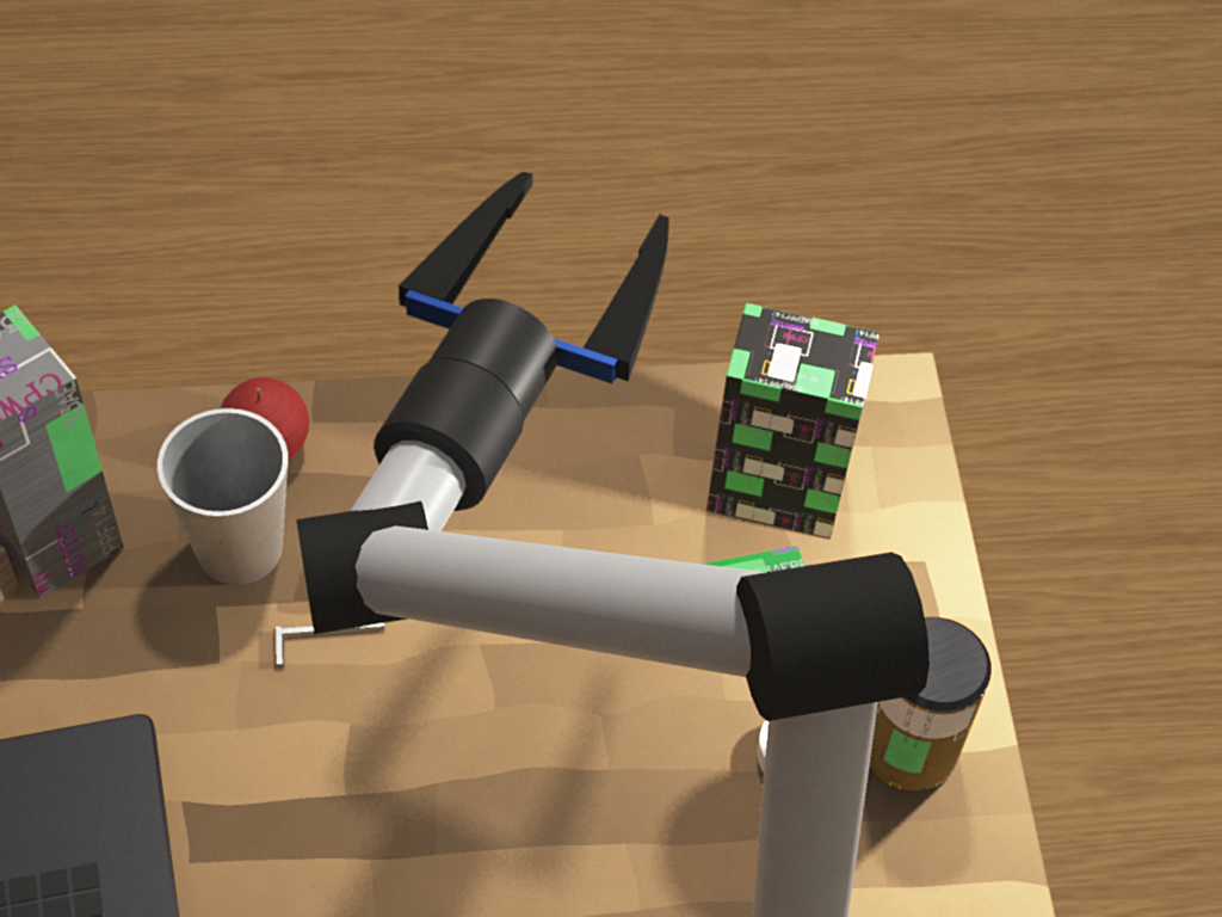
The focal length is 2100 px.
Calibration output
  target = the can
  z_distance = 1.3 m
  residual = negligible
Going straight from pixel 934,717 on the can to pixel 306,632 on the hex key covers 0.4 m.
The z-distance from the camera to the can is 1.3 m.
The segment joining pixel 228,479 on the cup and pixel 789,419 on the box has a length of 0.4 m.
